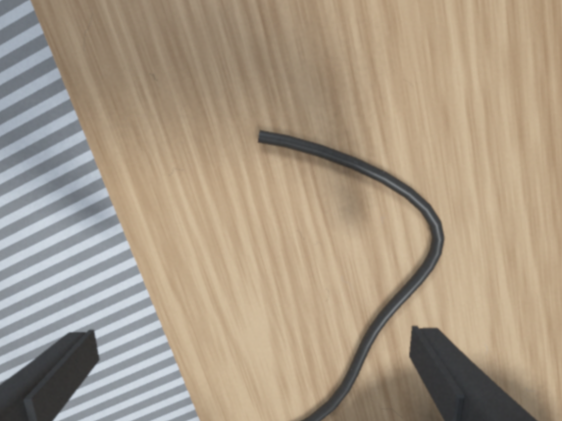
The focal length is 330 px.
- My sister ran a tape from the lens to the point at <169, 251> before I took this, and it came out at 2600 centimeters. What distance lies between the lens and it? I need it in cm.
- Roughly 15.8 centimeters. The 2600 centimeters figure must have the wrong number or unit.
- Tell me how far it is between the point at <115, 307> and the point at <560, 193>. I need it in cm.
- 21.8 centimeters
